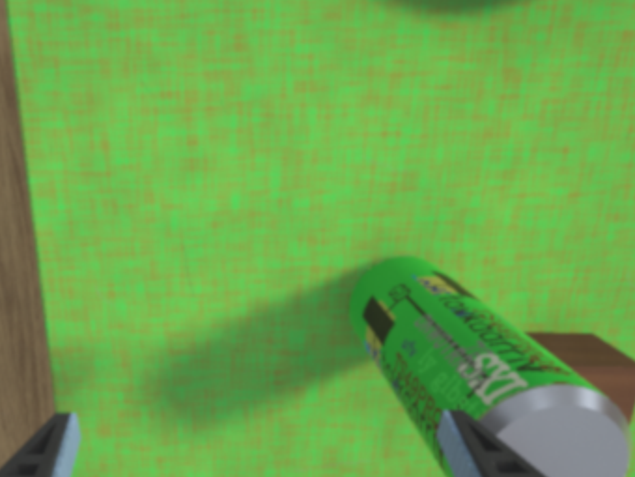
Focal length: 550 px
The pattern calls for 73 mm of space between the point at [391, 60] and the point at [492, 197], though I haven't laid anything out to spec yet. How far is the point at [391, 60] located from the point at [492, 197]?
85 mm.
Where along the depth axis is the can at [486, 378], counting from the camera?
180 mm.
